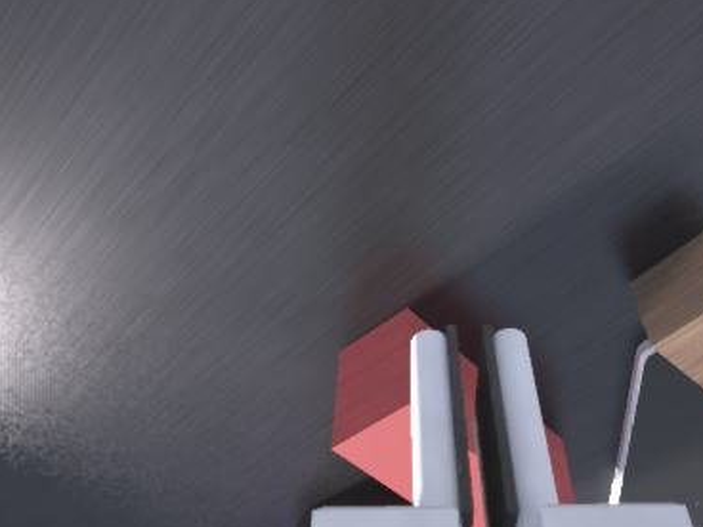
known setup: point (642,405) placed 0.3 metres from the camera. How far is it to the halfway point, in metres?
0.15 metres
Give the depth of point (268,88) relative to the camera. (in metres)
about 0.231 metres
